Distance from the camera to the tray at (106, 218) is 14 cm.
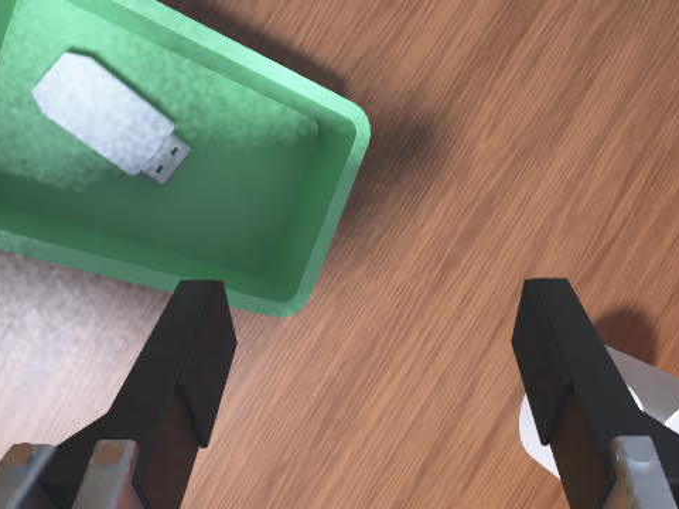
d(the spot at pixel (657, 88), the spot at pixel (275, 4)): 17 cm
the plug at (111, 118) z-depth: 13 cm
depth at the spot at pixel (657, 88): 21 cm
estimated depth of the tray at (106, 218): 14 cm
